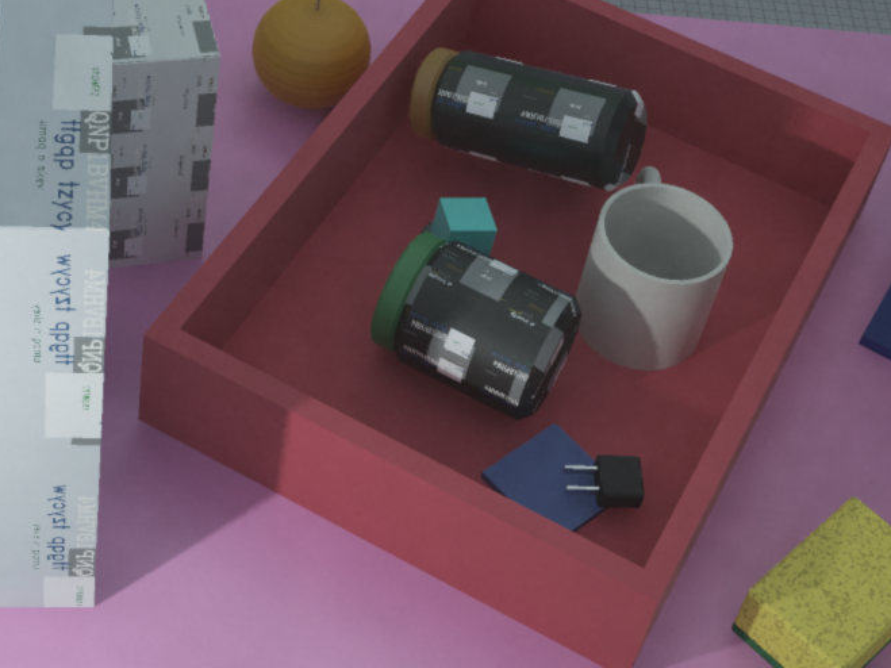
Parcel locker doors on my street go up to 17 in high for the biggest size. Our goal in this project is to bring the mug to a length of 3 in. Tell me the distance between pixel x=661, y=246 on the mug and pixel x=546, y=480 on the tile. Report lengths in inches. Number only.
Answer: 7.1
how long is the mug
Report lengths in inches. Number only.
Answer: 4.3
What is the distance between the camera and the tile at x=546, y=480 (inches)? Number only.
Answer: 43.1
